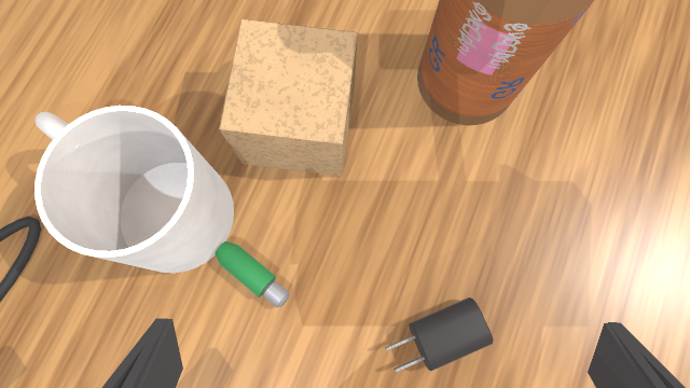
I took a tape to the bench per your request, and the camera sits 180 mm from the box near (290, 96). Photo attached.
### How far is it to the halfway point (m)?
It works out to 0.09m.

